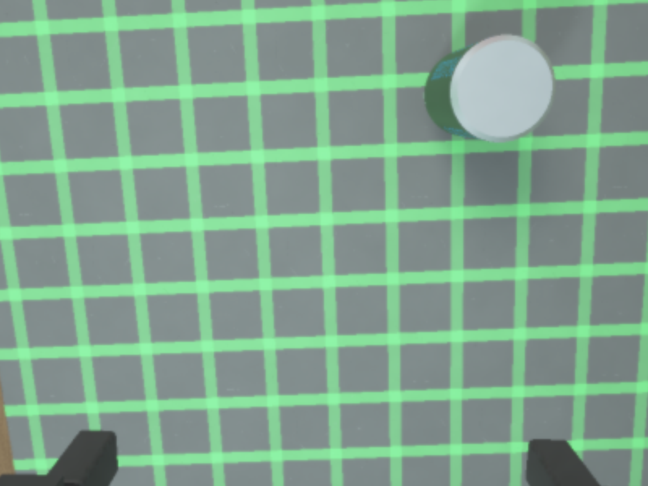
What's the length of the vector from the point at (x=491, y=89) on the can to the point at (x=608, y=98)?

roughly 174 millimetres

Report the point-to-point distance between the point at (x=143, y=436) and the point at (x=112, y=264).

roughly 179 millimetres

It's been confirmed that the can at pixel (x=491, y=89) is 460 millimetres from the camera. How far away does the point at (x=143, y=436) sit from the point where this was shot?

roughly 646 millimetres

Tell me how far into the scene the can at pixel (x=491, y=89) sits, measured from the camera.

460 millimetres

